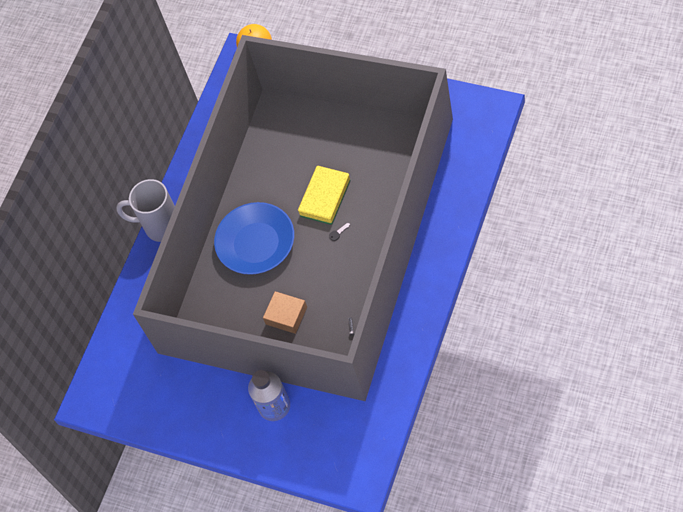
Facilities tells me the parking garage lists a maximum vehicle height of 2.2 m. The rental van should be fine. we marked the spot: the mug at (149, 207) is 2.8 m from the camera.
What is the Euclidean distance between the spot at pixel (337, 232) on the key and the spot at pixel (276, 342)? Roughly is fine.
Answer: approx. 0.3 m
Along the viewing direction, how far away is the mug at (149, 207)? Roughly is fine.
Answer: 2.8 m
